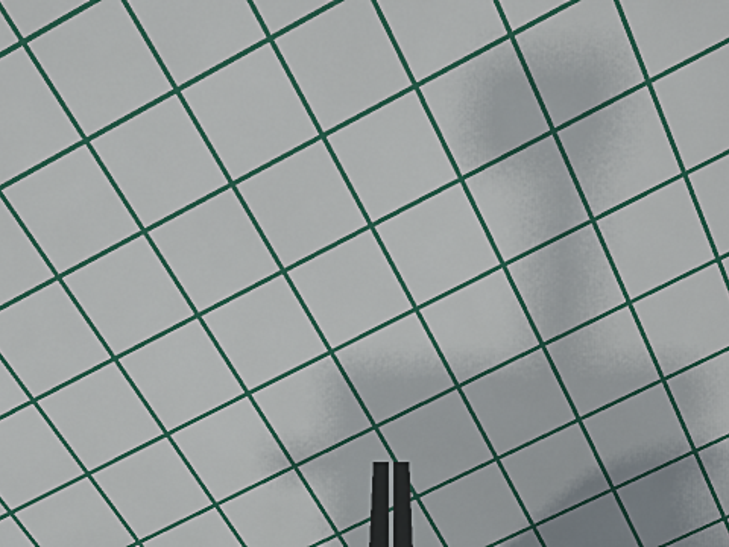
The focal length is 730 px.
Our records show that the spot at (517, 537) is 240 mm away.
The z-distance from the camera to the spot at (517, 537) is 240 mm.
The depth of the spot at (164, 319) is 216 mm.
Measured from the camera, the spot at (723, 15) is 194 mm away.
